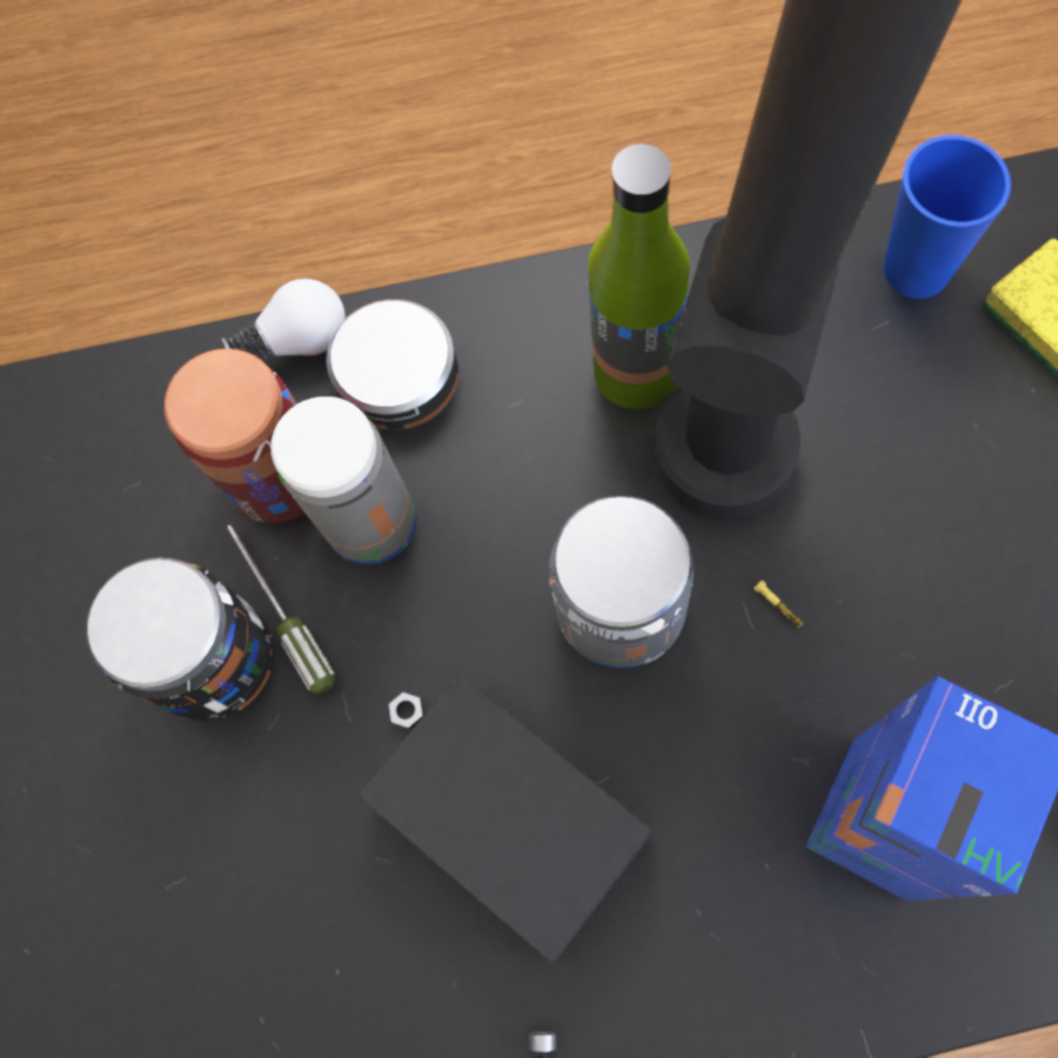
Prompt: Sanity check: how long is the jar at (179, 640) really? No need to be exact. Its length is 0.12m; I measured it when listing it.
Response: 0.12m

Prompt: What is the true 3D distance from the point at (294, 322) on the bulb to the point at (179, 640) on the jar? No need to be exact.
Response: 0.25m

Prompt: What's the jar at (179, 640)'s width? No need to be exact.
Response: 0.08m

